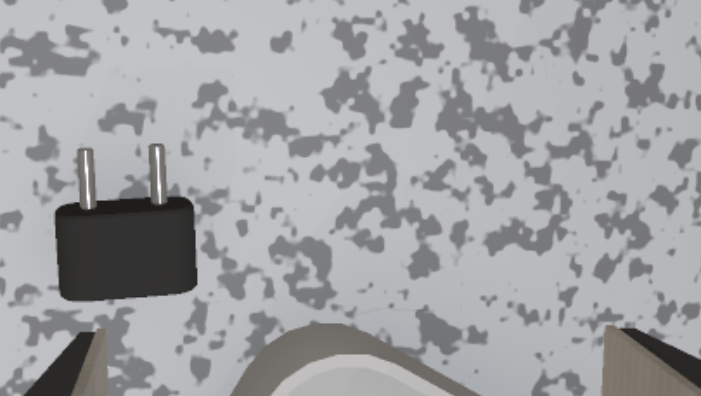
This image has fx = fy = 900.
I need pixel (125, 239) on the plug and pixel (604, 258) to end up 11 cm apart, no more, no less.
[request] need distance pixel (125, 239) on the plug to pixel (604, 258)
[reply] 14.9 cm.
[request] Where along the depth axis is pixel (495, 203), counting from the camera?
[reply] 27.8 cm.
